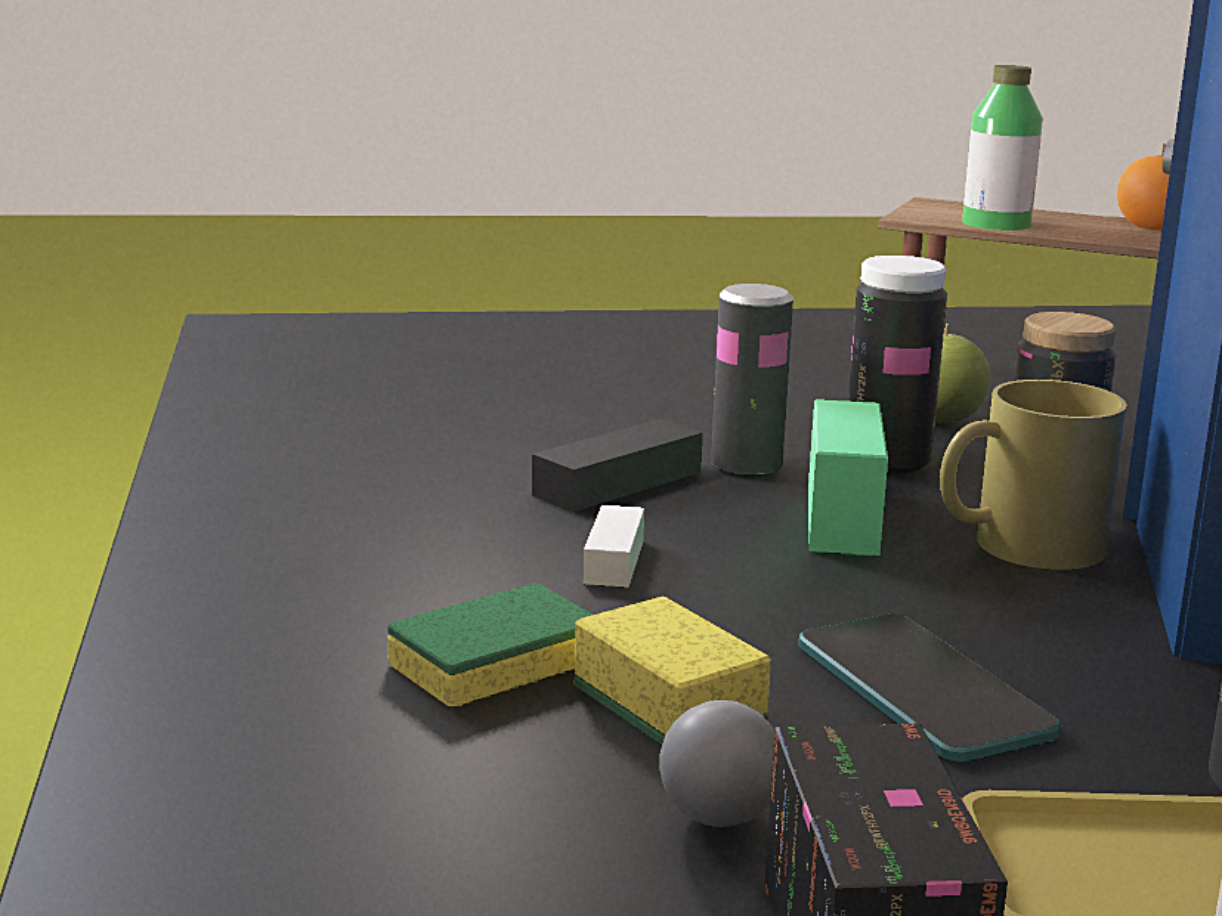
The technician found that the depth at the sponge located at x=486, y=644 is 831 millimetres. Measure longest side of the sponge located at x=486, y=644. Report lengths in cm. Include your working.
Distance from the camera = 83.1 cm (from the question)
Endpoints: (398, 671), (575, 623)
Size in pixels = sqrt((575 - 398)^2 + (671 - 623)^2) = 183 px
Focal length: about 1660 px
Physical size = distance from the camera * size in pixels / focal length = 83.1 * 183 / 1660 = 9.2 cm
